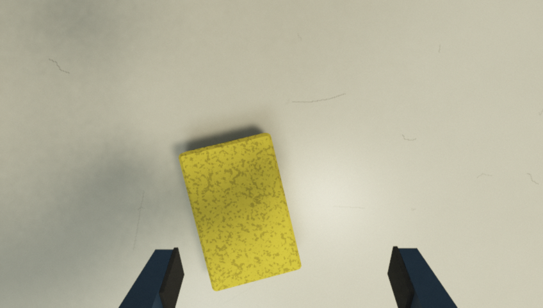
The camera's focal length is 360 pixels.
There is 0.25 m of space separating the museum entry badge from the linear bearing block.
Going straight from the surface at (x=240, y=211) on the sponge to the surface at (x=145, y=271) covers 0.12 m.
